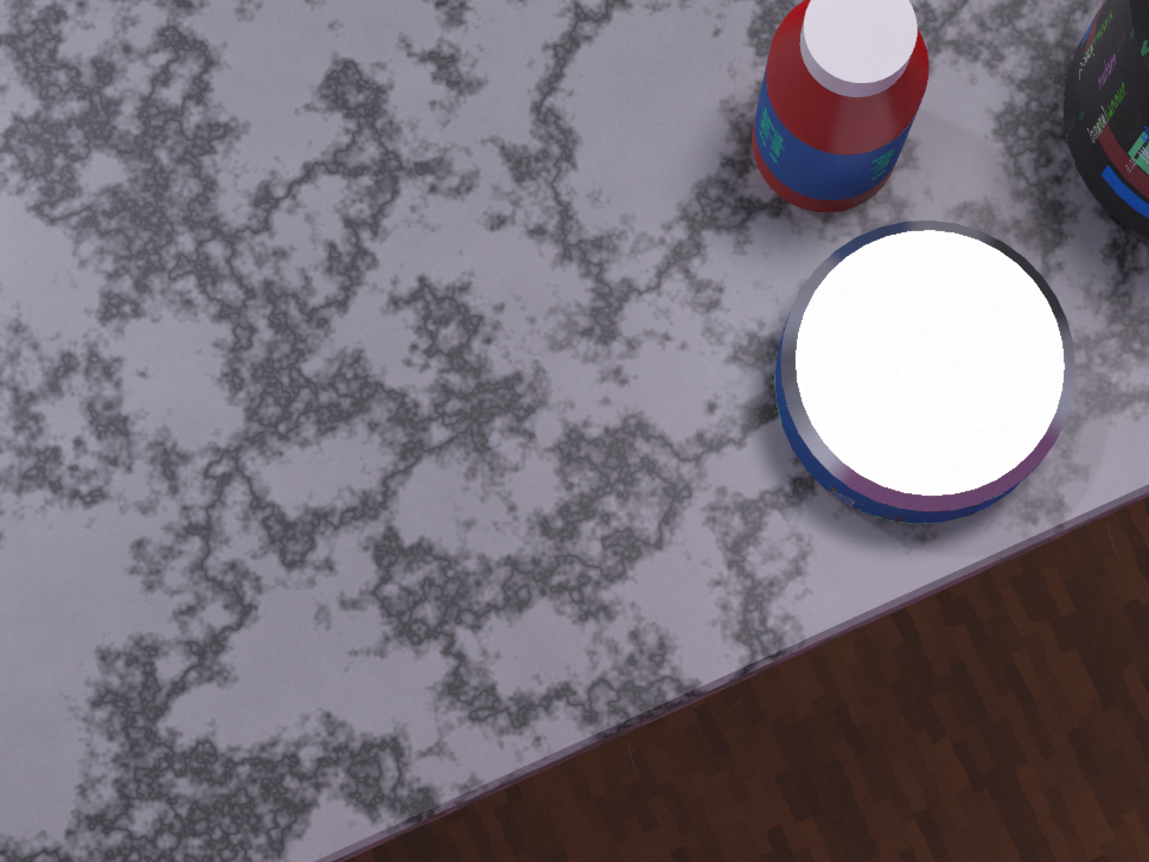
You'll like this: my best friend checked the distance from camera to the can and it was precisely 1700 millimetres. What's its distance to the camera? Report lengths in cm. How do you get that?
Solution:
Depth = 170.0 cm (given)
So the depth is 170.0 cm.
